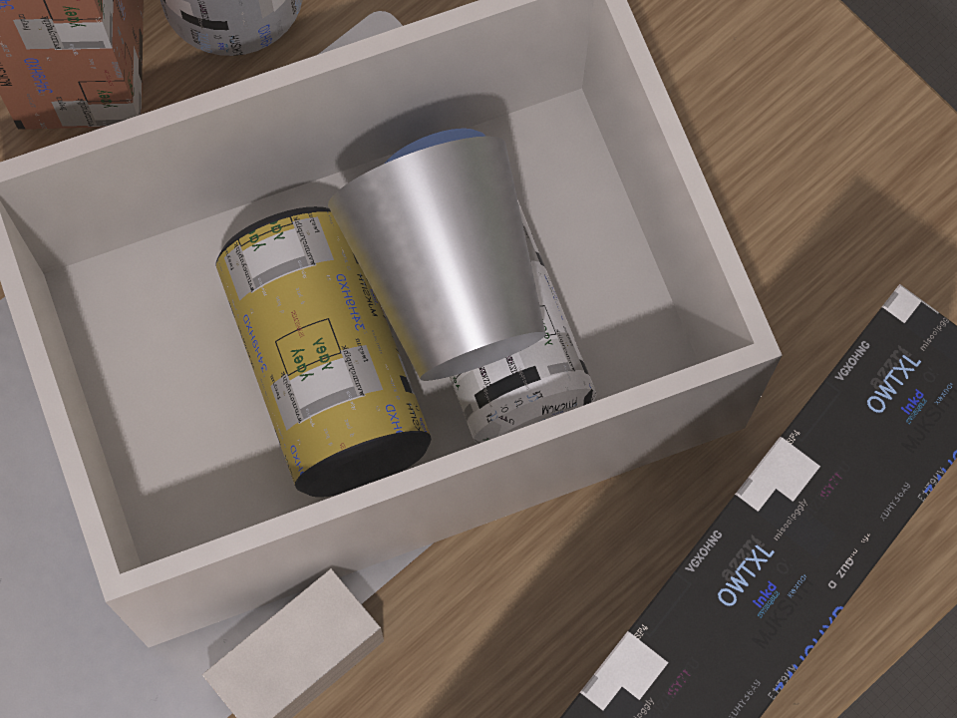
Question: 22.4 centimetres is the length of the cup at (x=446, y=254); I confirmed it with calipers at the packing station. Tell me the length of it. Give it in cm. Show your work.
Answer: Physical span ≈ 22.4 cm (as stated)
There's nothing to calculate: the length is 22.4 cm.
